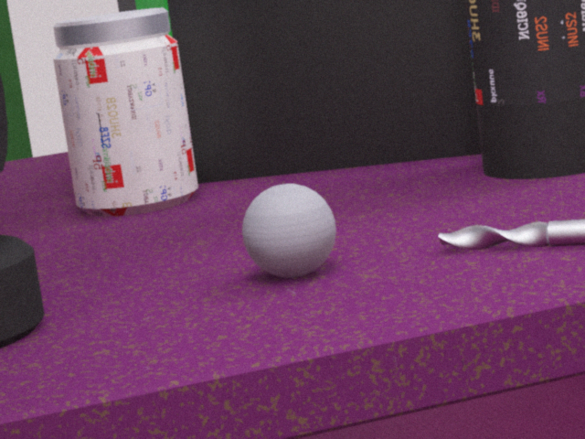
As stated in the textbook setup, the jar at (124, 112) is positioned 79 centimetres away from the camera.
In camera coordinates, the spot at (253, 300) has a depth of 57.4 centimetres.
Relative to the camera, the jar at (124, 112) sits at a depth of 79 centimetres.
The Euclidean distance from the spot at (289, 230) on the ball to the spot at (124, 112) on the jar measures 23.5 centimetres.
